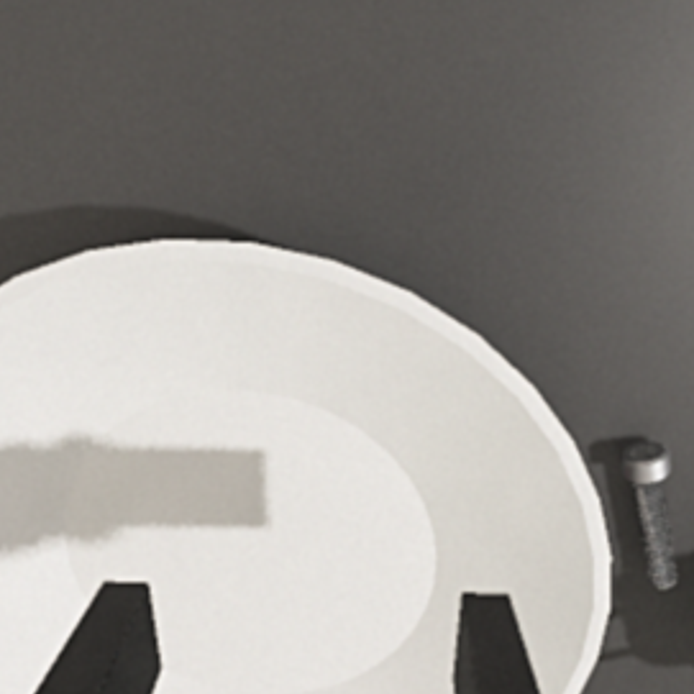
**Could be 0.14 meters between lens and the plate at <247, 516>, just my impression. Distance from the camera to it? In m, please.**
0.158 meters, roughly.

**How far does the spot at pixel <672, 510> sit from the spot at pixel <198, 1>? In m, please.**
The distance is about 0.134 meters.

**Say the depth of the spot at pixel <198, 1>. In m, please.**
I'd say 0.13 meters.

